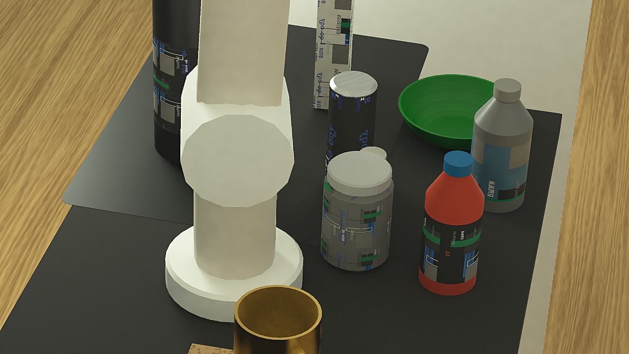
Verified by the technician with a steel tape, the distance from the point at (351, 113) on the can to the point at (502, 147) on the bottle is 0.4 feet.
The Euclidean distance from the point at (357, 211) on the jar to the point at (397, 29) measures 1.8 feet.
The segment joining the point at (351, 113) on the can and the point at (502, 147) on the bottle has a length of 0.4 feet.
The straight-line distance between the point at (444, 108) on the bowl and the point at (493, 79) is 1 foot.
